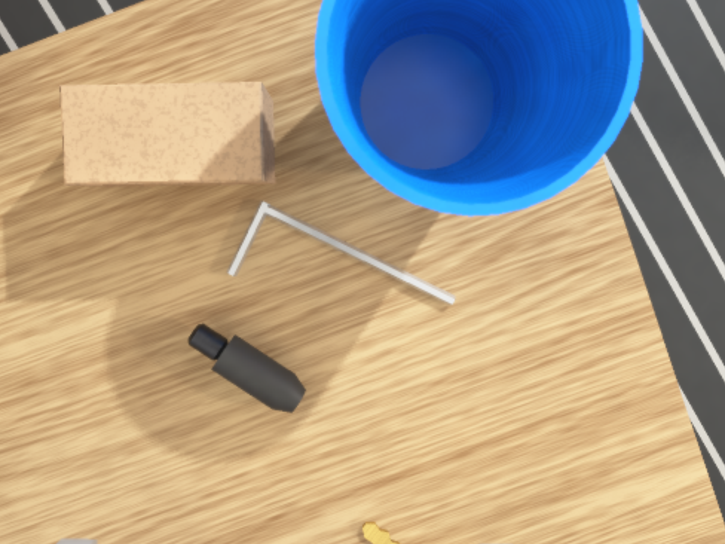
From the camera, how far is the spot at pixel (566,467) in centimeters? 26.8
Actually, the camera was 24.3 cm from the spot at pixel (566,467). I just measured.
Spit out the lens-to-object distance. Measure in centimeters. 24.3
